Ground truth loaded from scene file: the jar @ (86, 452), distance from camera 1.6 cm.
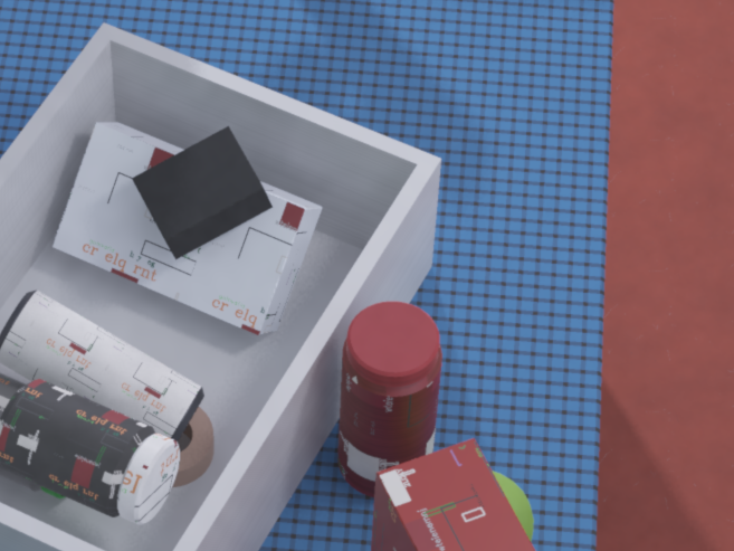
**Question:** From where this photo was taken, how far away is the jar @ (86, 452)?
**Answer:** 1.6 cm can't be right. It looks like about 1.6 metres.

